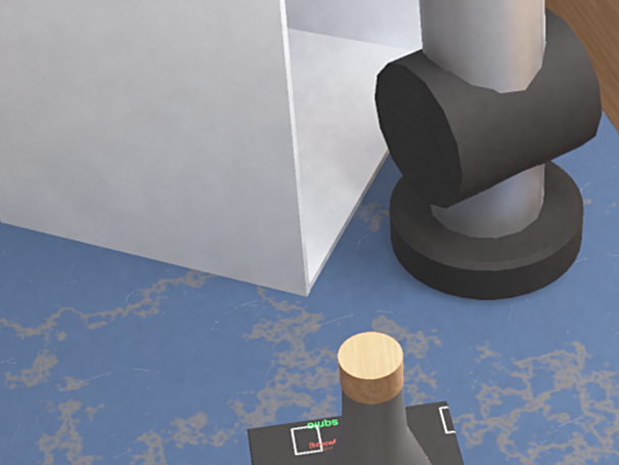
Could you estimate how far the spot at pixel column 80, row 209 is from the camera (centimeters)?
116.1

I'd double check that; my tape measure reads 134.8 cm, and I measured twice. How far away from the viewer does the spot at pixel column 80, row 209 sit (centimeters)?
134.8

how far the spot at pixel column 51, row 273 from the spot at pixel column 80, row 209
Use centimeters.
5.9

